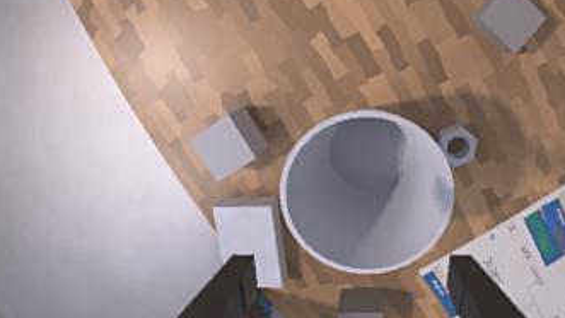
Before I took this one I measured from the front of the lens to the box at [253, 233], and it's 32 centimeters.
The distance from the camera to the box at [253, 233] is 32 centimeters.
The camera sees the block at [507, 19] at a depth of 22 centimeters.
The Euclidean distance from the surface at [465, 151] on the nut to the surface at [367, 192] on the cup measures 8 centimeters.
